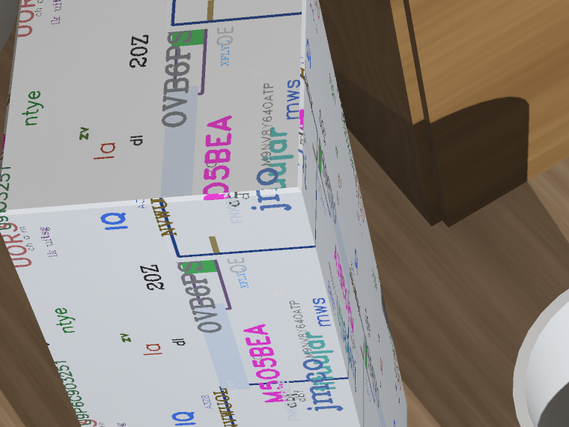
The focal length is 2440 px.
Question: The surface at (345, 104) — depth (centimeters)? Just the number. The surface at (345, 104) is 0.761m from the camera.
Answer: 76.1

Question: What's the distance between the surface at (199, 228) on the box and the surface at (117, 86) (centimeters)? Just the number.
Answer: 3.9

